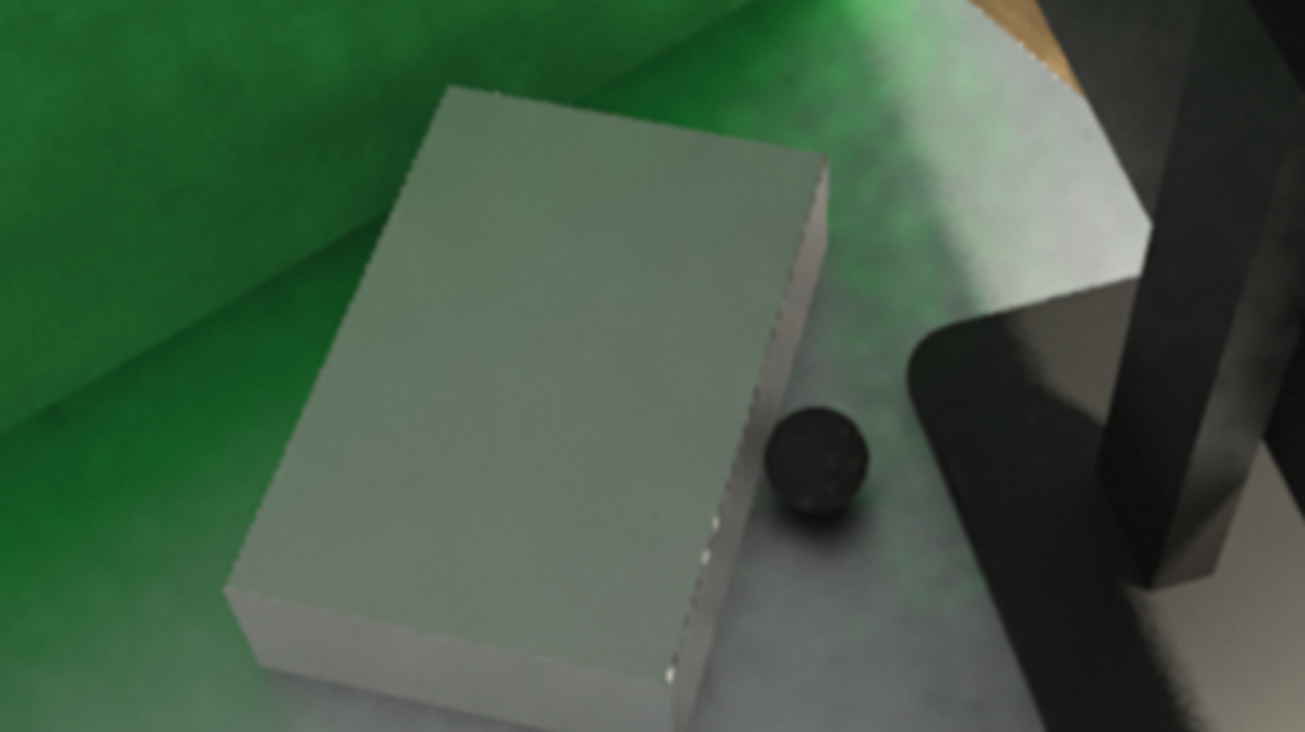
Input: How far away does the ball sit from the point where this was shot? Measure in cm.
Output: 73.9 centimetres from the camera.
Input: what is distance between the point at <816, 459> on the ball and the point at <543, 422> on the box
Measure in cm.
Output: About 10.1 centimetres, straight-line.
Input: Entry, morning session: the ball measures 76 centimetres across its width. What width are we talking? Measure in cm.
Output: 76 centimetres can't be right. It looks like about 3.8 centimetres.
